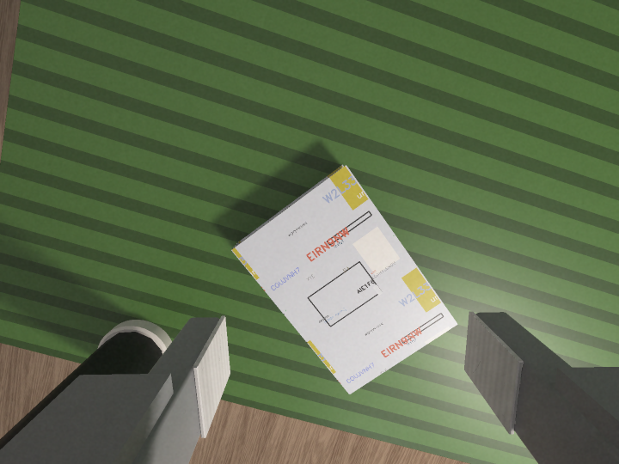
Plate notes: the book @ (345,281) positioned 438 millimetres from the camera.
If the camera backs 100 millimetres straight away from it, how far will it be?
538 millimetres
